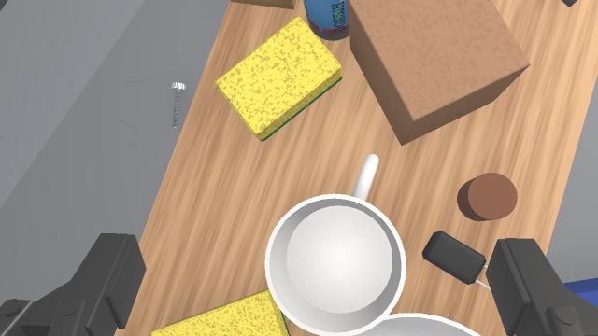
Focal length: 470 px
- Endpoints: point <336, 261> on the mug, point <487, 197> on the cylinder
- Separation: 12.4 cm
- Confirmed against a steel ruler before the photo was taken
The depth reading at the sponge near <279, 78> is 37.5 cm.
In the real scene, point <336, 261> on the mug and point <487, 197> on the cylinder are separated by 12.4 cm, point to point.
